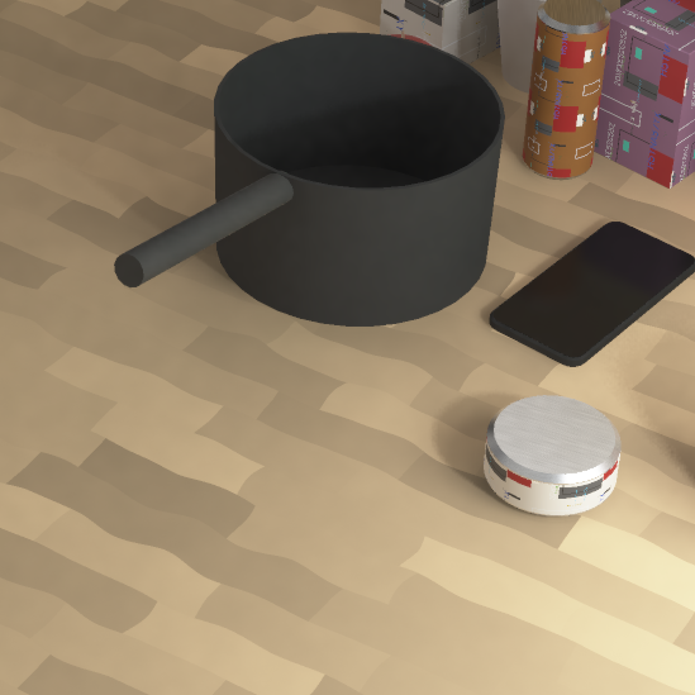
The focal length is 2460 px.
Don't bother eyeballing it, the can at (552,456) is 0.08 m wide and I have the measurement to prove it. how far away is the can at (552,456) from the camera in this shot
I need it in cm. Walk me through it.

Physical size ≈ 8.0 cm (as stated)
Endpoints: (485, 446), (617, 465)
Apparent size = √((617 − 485)² + (465 − 446)²) = 133 px
Depth = focal length × physical size ÷ apparent size = 2460 × 8.0 ÷ 133 = 148.0 cm
